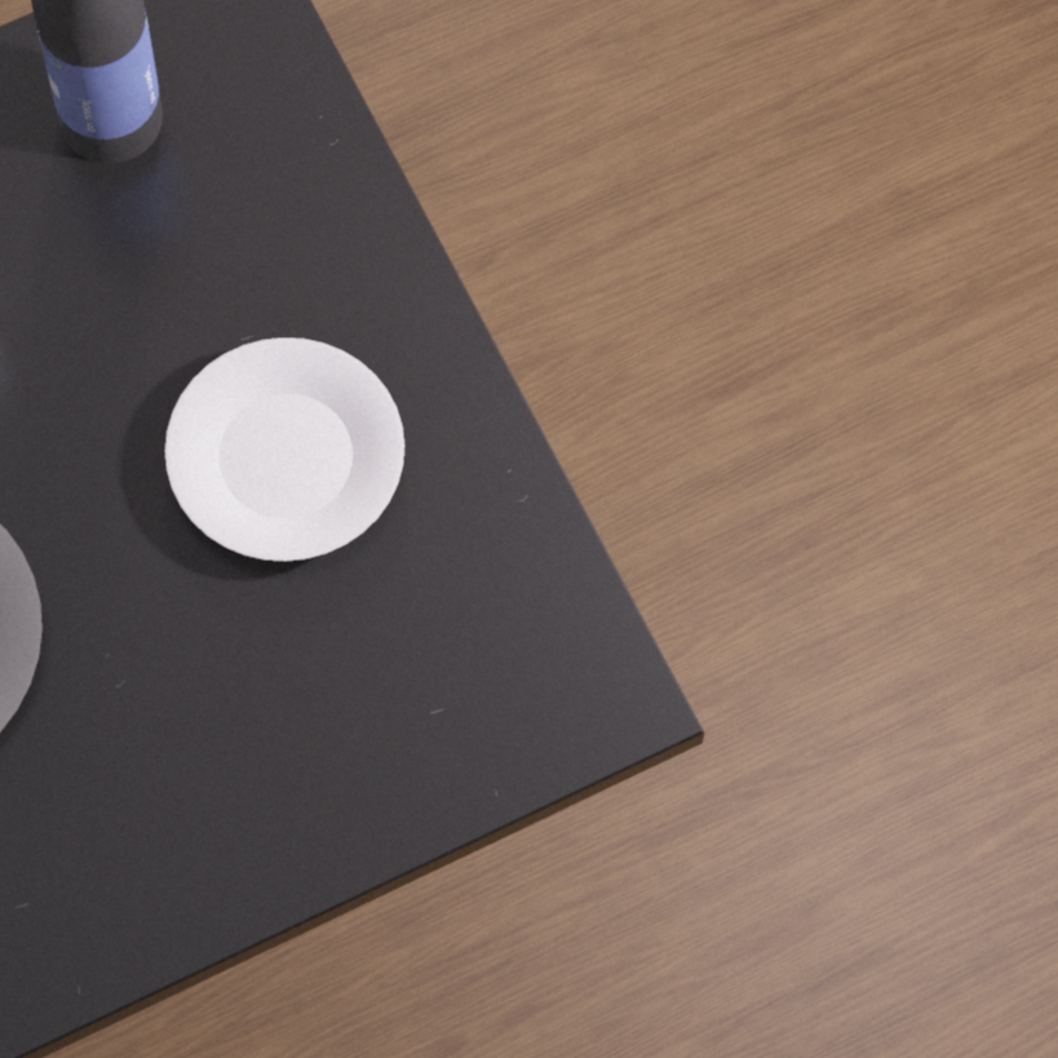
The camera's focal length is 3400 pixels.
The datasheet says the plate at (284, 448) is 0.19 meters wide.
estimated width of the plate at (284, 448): 0.19 meters.
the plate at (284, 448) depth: 2.73 meters.
